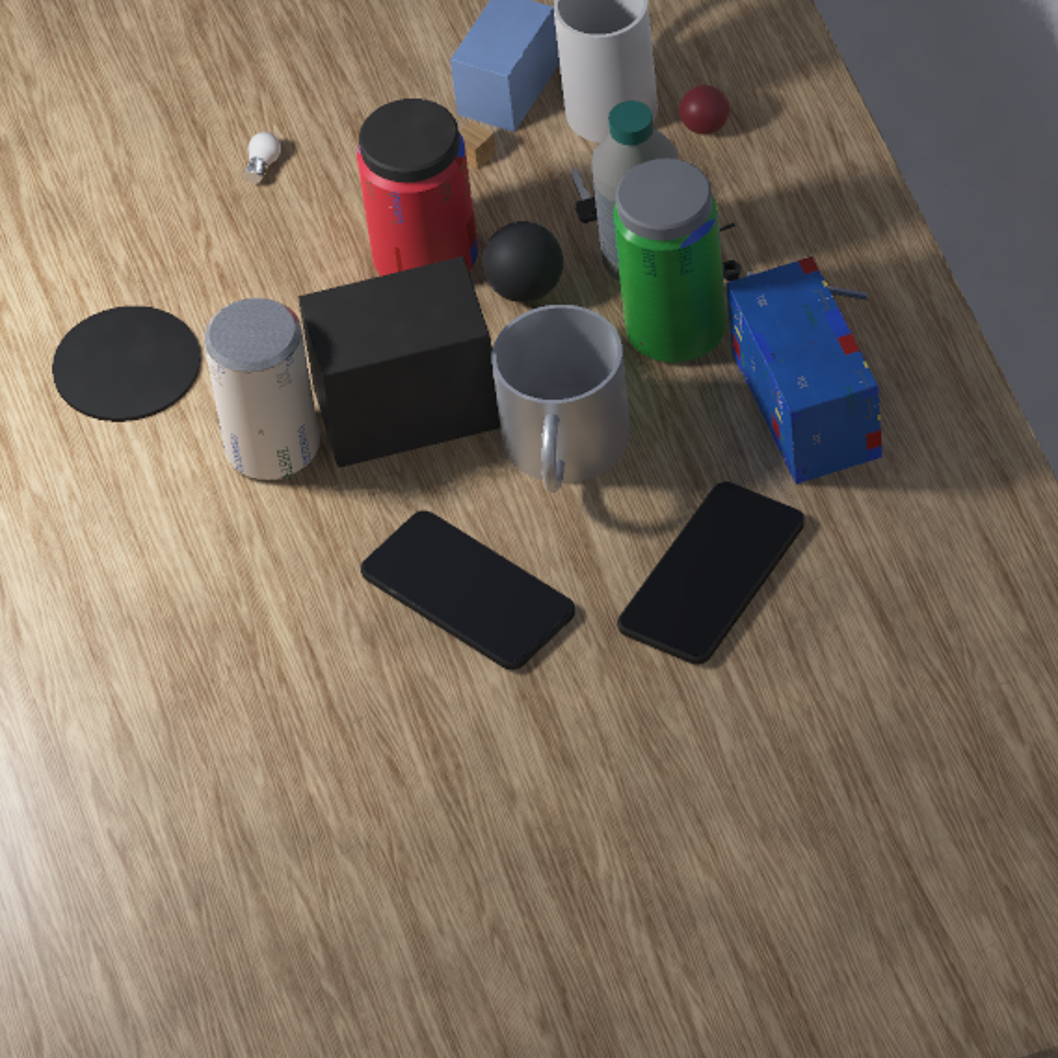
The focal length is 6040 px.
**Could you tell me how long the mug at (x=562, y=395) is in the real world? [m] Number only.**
0.12

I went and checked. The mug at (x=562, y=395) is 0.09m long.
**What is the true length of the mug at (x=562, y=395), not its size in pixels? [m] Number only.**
0.09

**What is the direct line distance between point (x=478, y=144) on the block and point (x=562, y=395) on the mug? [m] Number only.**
0.17

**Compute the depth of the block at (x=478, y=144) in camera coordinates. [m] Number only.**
3.18

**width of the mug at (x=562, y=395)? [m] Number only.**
0.06

